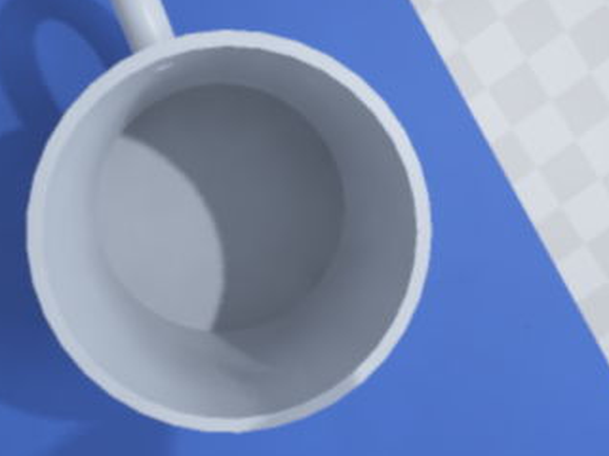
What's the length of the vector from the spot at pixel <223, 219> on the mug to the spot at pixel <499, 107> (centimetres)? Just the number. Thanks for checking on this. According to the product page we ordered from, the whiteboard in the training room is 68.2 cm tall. 9.8
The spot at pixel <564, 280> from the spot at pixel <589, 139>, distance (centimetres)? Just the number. 4.8
